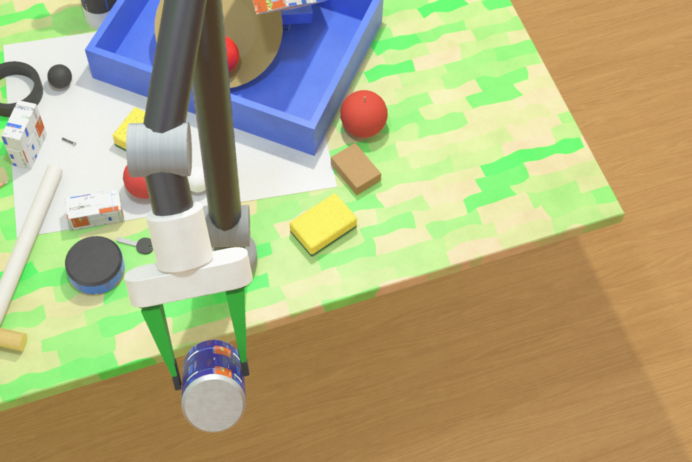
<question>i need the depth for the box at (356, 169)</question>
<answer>About 1.83m.</answer>
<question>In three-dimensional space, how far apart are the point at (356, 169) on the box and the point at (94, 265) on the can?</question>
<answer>About 0.43m.</answer>
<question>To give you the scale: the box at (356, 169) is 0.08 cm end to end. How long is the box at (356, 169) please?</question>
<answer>About 0.08m, going by the photo. Is 0.08 cm a typo?</answer>
